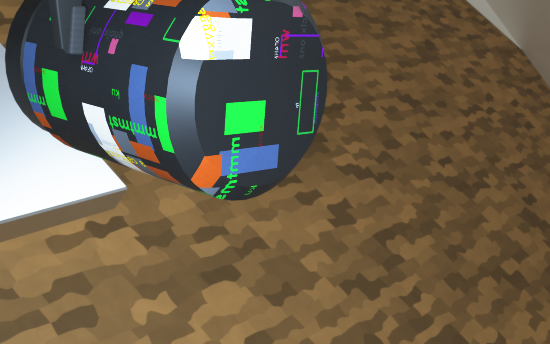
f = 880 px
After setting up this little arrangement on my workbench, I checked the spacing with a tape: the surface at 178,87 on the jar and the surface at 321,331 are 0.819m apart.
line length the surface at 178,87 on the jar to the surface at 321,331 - 0.819m
